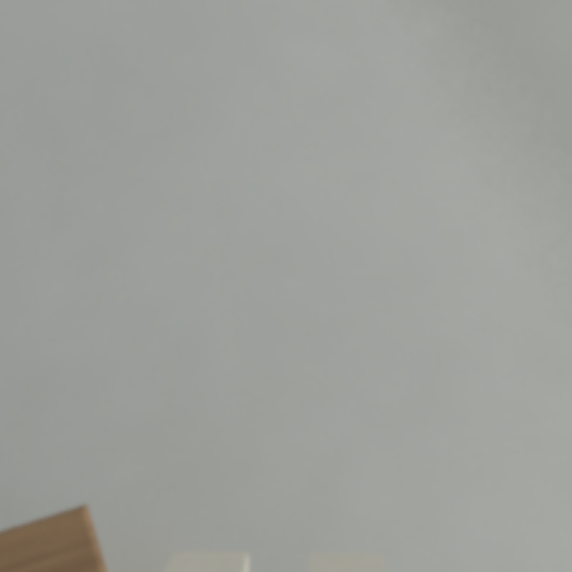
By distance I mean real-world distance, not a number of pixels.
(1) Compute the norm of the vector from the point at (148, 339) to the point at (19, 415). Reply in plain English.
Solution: It's about 3.1 centimetres.
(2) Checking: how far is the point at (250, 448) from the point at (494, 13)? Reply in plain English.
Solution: roughly 13.4 centimetres
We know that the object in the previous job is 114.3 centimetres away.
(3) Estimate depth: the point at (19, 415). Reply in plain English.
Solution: Roughly 25.9 centimetres.
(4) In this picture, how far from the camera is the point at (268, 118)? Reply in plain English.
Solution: It's roughly 29.6 centimetres from the lens.
